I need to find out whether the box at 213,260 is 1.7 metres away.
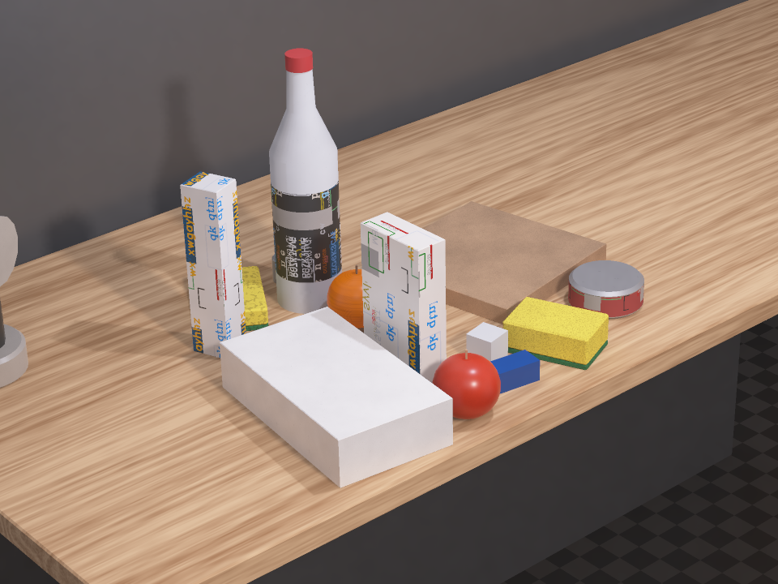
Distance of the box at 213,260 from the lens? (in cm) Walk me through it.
Actual span ≈ 5.8 cm
Endpoints: (186, 266), (240, 261)
Span in the image = √((240 - 186)² + (266 - 261)²) = 54 px
Focal length ≈ 1910 px
Distance = focal length × actual span / span in the image = 1910 × 5.8 / 54 = 205.1 cm
